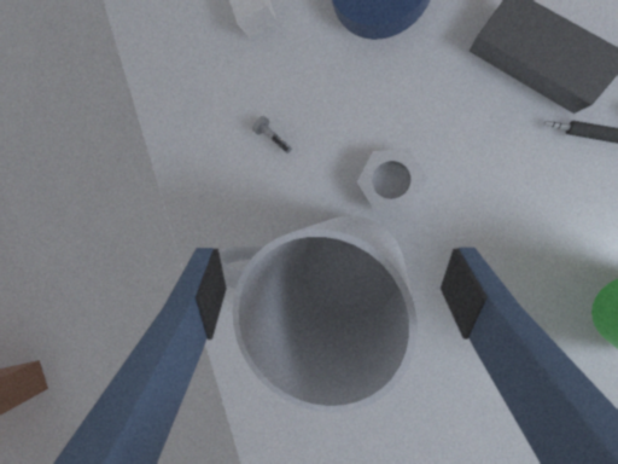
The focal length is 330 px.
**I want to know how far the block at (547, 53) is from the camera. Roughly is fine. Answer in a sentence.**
Its depth is about 0.18 metres.

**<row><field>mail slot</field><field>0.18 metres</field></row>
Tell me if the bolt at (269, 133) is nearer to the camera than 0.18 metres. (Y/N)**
N

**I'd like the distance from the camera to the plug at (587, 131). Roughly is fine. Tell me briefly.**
Estimated at 0.19 metres.

